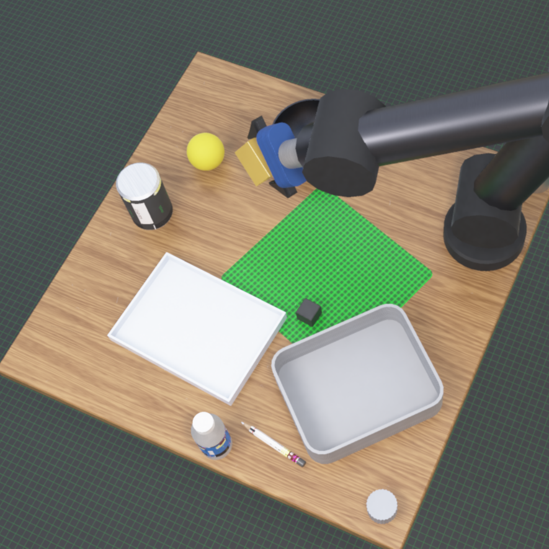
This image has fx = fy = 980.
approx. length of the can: 0.12 metres
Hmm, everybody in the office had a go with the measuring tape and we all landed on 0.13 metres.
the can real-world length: 0.13 metres
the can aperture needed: 0.08 metres
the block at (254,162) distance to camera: 1.66 metres
